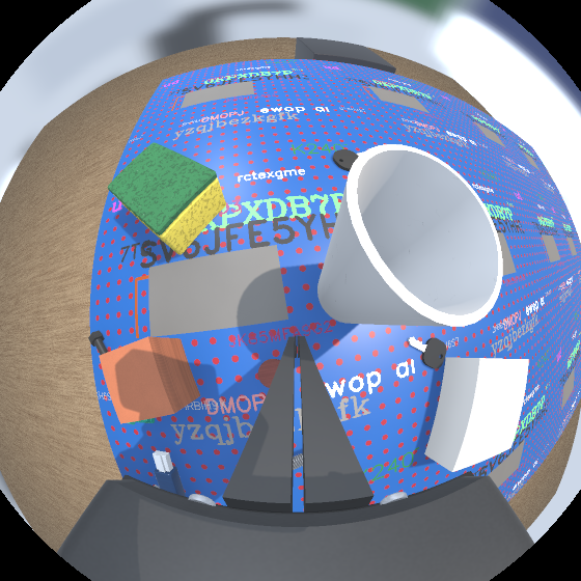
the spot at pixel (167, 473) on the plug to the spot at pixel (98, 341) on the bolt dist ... 114 millimeters
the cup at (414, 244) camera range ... 102 millimeters
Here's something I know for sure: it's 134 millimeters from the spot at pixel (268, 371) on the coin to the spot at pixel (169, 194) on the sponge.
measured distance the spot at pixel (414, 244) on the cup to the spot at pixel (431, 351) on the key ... 94 millimeters
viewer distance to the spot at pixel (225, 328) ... 143 millimeters
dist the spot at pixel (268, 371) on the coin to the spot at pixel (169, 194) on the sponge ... 134 millimeters
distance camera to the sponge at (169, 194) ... 119 millimeters
